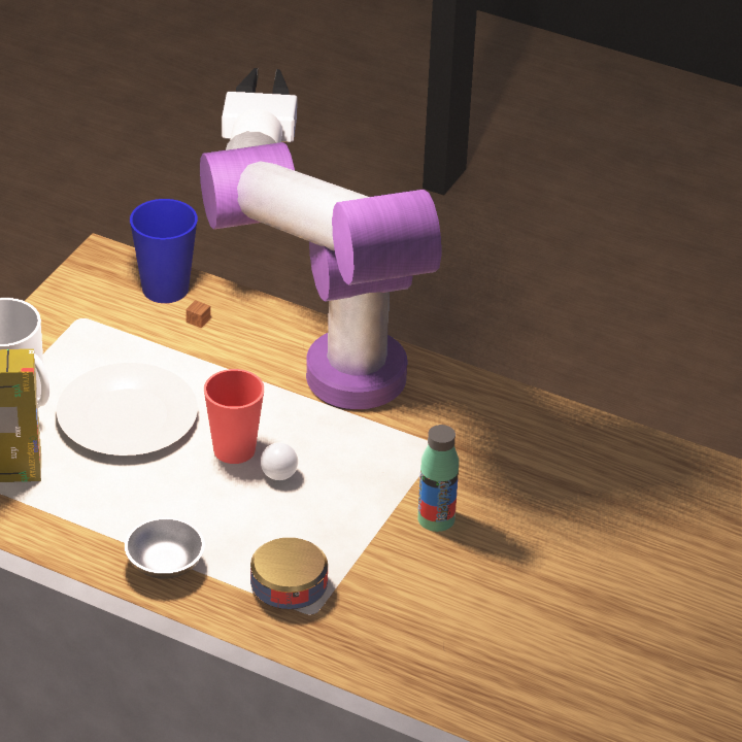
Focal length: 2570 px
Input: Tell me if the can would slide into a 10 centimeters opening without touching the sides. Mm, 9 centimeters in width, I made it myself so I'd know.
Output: Yep
